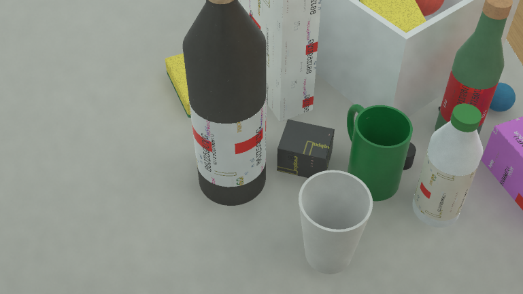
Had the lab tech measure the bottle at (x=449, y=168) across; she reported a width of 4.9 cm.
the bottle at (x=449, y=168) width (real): 4.9 cm
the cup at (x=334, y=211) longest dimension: 10.1 cm
